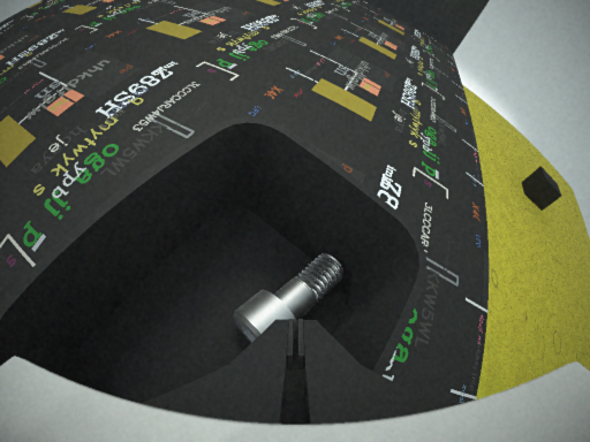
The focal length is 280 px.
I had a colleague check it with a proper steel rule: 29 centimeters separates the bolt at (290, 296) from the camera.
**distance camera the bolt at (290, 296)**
29 centimeters

